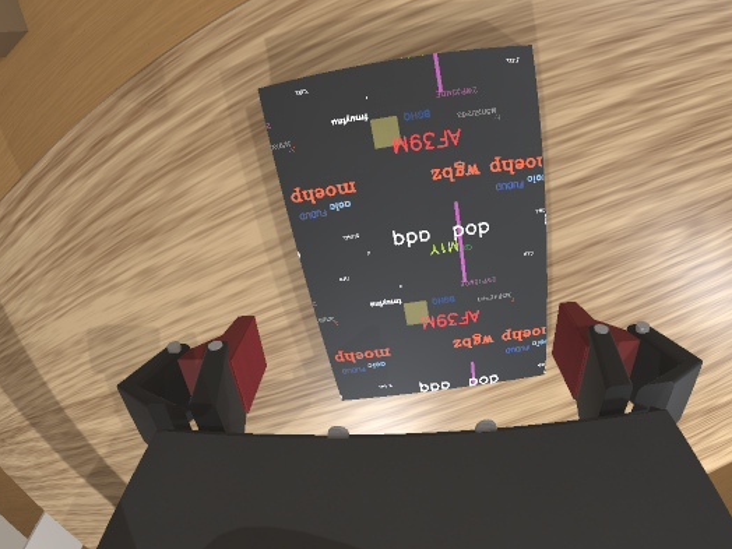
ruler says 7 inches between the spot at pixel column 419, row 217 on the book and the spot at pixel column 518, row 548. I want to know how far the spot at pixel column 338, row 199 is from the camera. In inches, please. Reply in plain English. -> That's 9 inches.
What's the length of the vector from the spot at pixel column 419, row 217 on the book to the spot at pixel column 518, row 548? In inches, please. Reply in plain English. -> Straight line: 7 inches.
